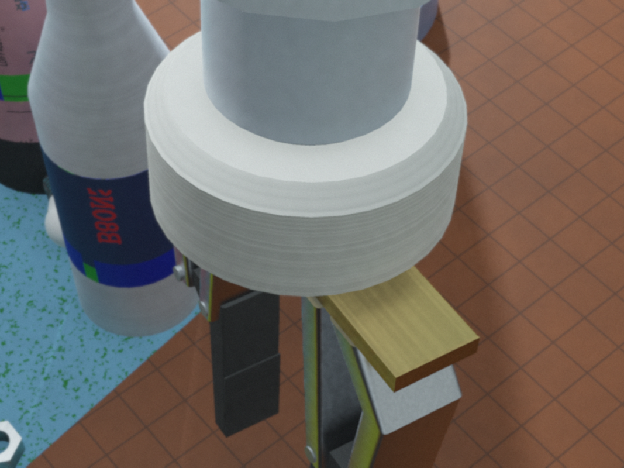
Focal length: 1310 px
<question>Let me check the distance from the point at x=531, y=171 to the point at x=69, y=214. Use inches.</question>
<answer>9.7</answer>
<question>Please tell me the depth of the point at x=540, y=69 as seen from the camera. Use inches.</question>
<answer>28</answer>
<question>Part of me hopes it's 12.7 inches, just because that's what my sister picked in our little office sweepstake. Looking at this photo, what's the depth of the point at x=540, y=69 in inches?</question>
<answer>28</answer>
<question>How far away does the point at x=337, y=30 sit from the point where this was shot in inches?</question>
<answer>9.5</answer>
